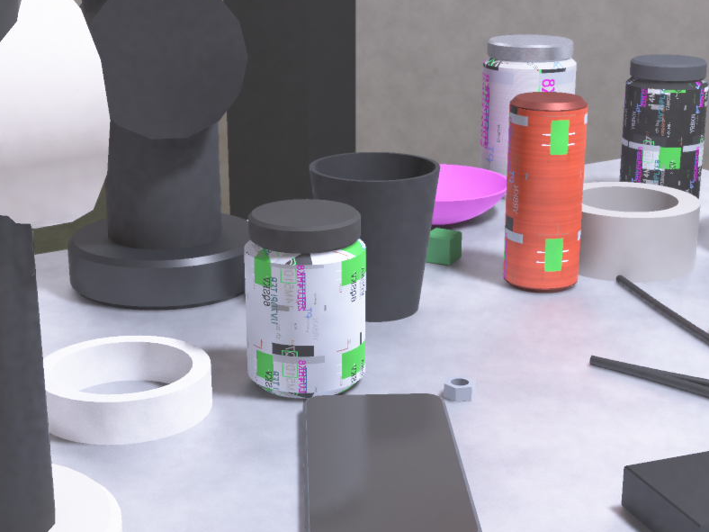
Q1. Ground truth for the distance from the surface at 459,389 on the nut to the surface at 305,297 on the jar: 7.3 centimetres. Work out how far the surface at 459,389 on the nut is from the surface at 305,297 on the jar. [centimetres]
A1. 7.3 centimetres

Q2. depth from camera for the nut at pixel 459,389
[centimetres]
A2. 50.3 centimetres

